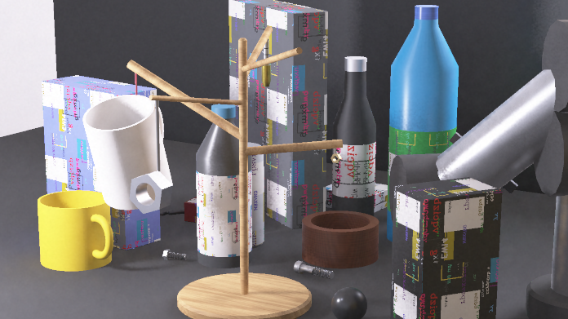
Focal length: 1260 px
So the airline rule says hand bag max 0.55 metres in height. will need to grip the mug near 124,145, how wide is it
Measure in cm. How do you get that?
Distance from the camera ≈ 142.7 cm
Edges: (91, 153), (156, 151)
Size in pixels = √((156 - 91)² + (153 - 151)²) = 65 px
Real size = distance from the camera · size in pixels / focal length = 142.7 · 65 / 1260 = 7.4 cm
